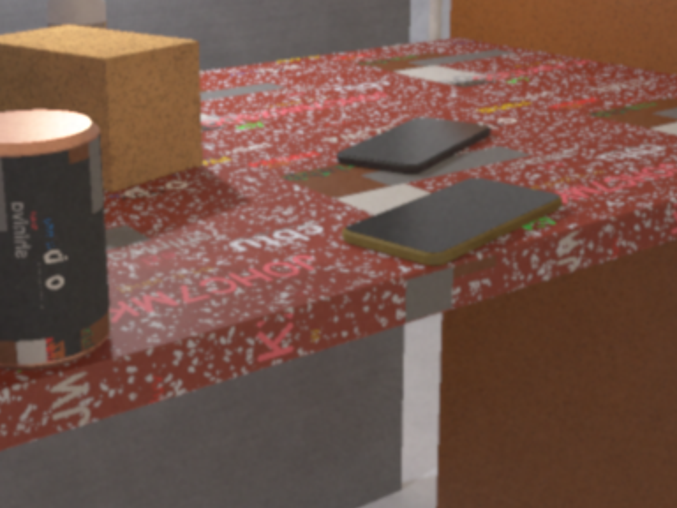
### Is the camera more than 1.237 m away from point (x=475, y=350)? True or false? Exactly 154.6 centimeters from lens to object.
True

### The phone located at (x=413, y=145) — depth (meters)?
0.865 m

